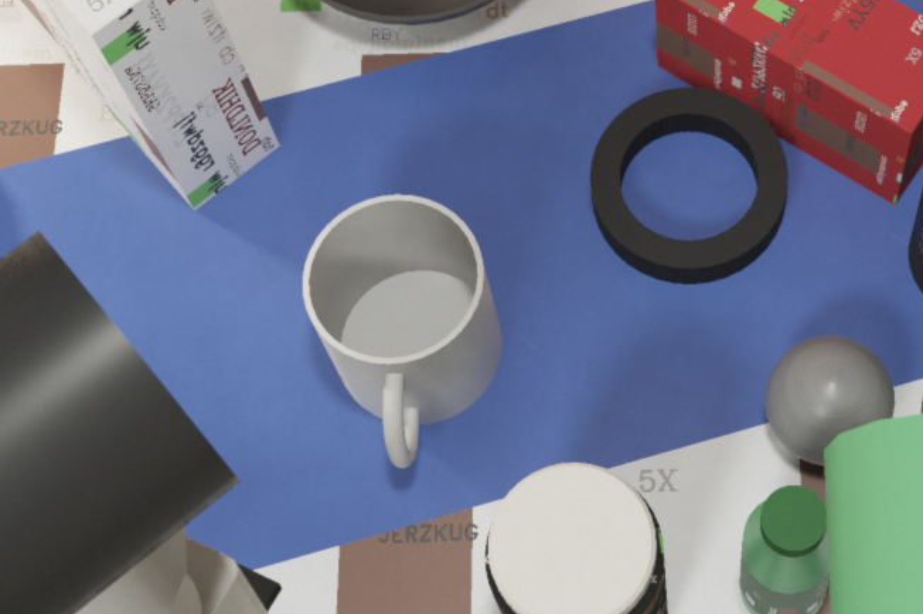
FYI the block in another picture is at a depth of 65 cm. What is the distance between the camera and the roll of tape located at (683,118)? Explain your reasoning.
True span ~ 10.6 cm
Edge pixels: (591, 186), (786, 186)
Span in the image = 786 - 591 = 195 px
Focal length ~ 1990 px
Depth = focal length * true span / span in the image = 1990 * 10.6 / 195 = 108.2 cm
